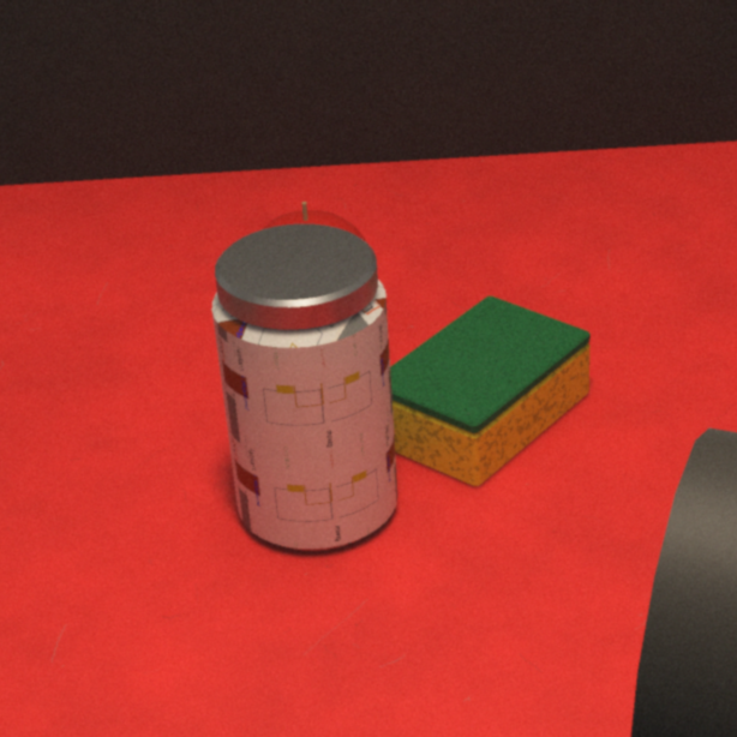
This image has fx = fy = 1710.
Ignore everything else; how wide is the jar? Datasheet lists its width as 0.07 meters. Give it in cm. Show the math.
Actual size = 7.0 cm (your figure)
No estimate is needed, so the answer is 7.0 cm.
